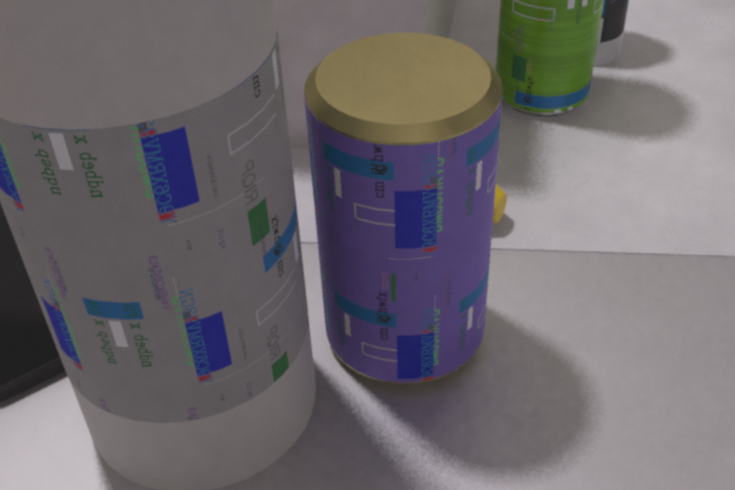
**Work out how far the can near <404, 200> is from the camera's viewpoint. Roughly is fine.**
0.29 metres

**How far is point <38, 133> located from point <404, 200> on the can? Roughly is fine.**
0.12 metres

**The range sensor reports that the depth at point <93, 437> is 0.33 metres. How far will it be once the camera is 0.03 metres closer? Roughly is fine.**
0.3 metres

